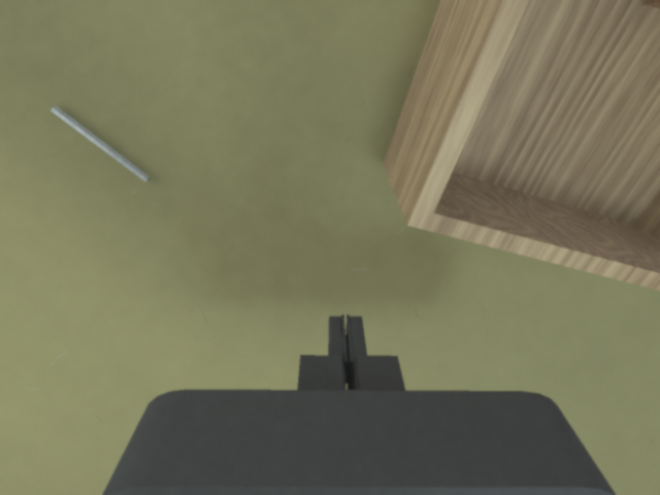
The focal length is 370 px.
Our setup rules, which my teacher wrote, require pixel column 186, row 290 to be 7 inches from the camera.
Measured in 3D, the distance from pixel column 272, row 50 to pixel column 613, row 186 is 7 inches.
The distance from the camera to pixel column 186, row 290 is 9 inches.
